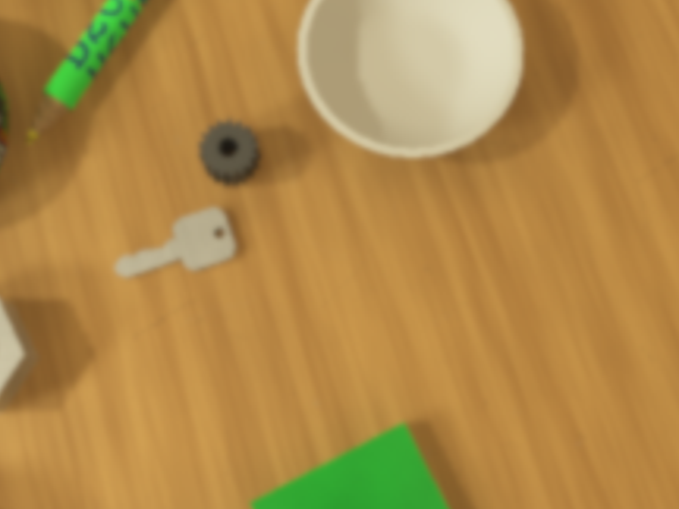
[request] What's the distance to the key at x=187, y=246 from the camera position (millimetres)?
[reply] 394 millimetres
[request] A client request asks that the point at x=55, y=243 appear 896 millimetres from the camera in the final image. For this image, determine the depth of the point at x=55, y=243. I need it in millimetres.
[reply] 398 millimetres
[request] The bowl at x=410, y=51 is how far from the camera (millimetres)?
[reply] 408 millimetres
